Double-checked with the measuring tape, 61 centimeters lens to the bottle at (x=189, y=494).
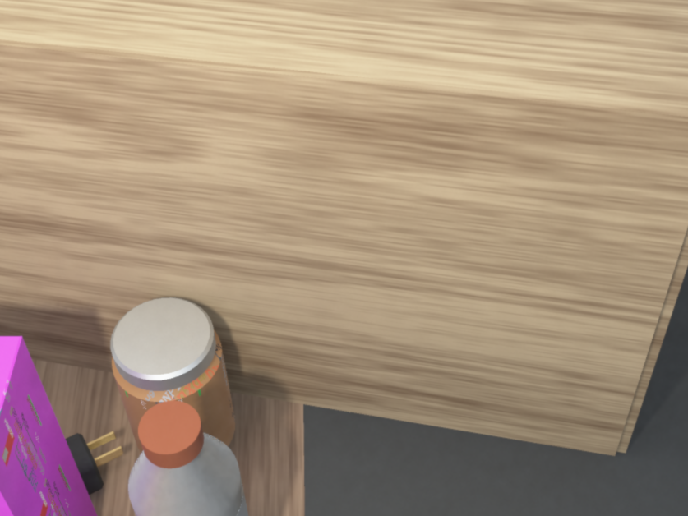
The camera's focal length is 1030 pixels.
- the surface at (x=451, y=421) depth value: 82 centimeters
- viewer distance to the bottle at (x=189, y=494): 61 centimeters
